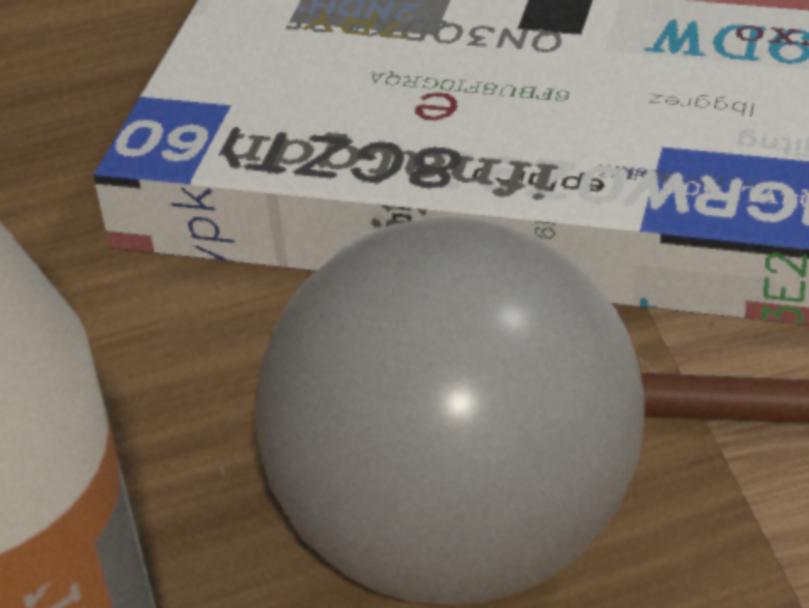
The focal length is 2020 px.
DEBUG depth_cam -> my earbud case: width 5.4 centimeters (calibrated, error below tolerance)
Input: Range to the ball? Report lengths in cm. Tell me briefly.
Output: That's 31 centimeters.
